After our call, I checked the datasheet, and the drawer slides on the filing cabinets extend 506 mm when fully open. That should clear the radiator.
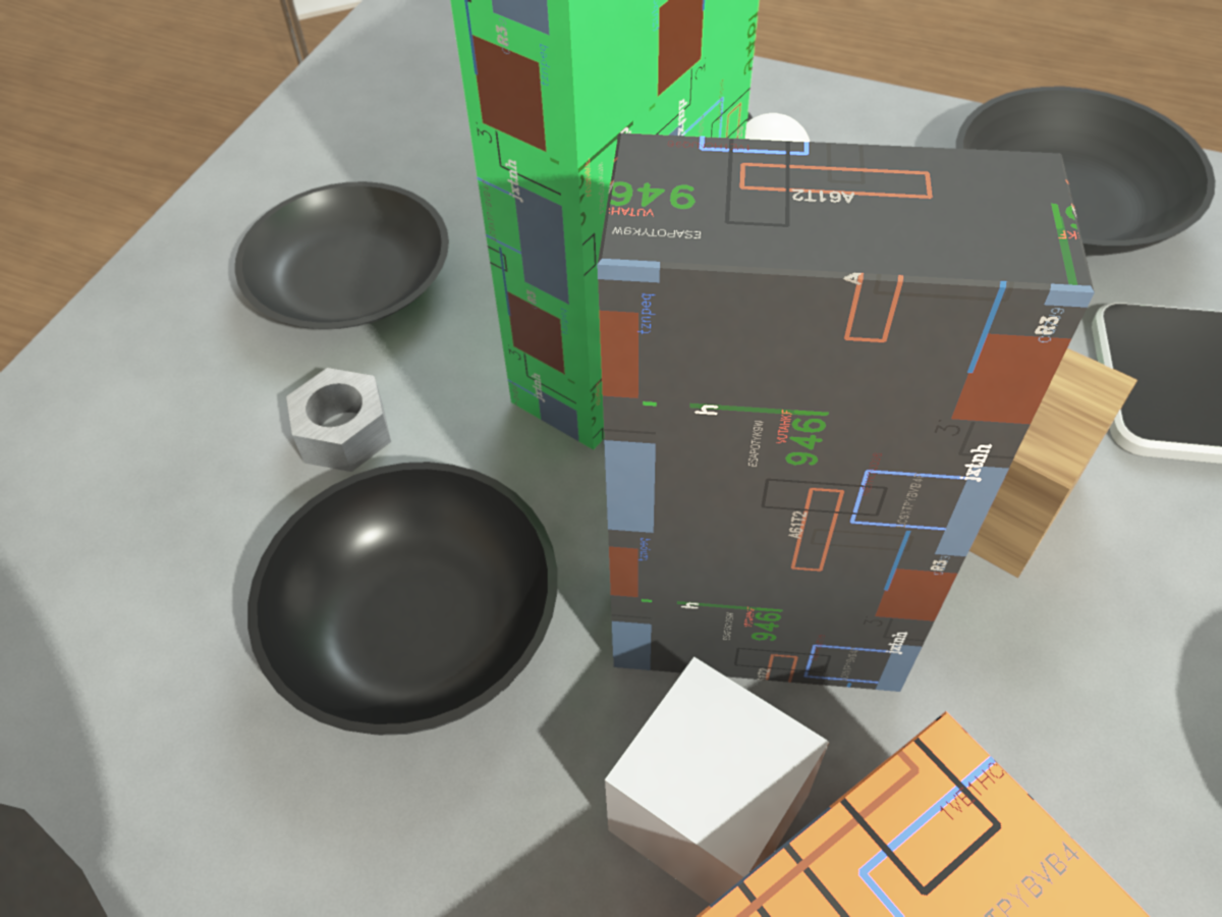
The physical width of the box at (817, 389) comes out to 89 mm.
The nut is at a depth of 391 mm.
